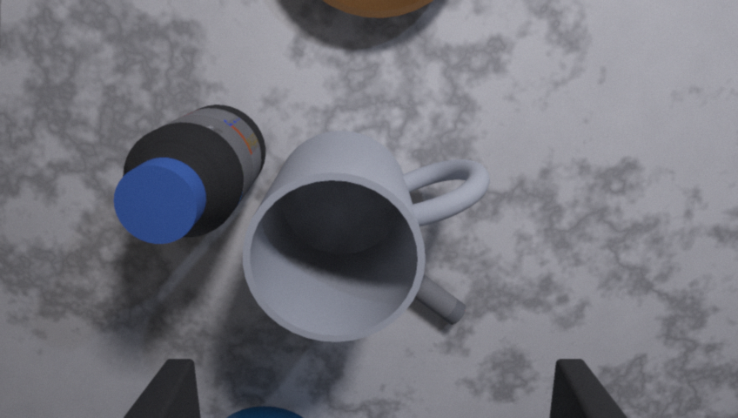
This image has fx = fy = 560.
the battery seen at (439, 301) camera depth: 12 inches
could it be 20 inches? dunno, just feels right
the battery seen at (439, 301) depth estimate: 12 inches
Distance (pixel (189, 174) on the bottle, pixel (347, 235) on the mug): 5 inches
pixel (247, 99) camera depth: 12 inches
